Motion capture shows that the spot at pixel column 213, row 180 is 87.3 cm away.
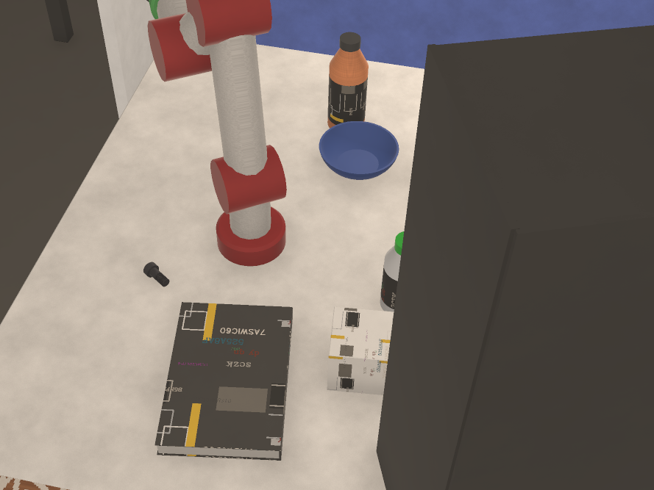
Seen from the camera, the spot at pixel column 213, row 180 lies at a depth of 87.3 cm.
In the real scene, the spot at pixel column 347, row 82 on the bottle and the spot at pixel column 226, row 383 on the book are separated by 37.6 cm, point to point.
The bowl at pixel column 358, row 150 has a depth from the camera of 102.6 cm.
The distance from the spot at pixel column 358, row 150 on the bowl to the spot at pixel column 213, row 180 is 21.5 cm.
